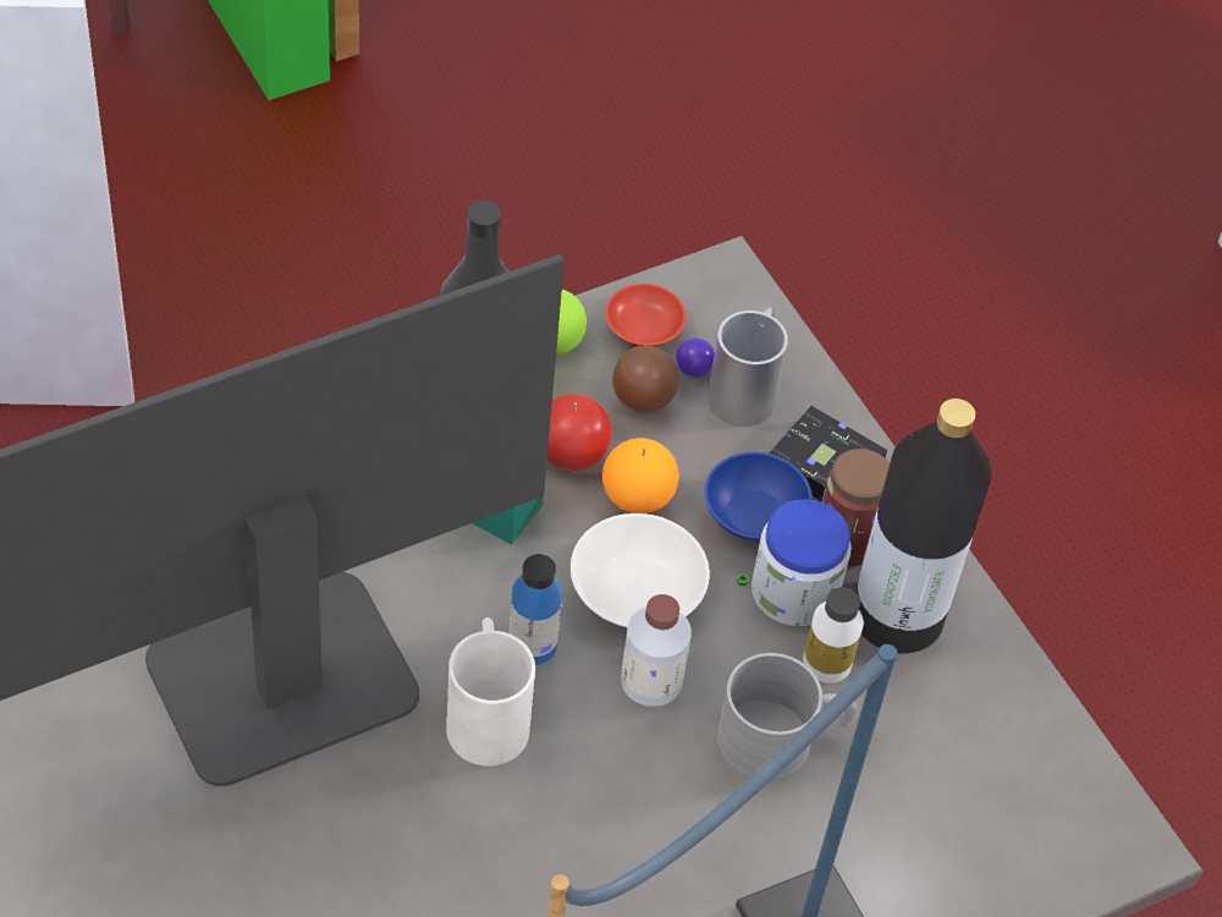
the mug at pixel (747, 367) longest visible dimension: 0.4 feet.
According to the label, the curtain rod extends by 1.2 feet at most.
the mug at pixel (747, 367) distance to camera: 8.1 feet.
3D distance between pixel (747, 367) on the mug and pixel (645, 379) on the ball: 0.3 feet.
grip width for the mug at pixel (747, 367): 0.2 feet.
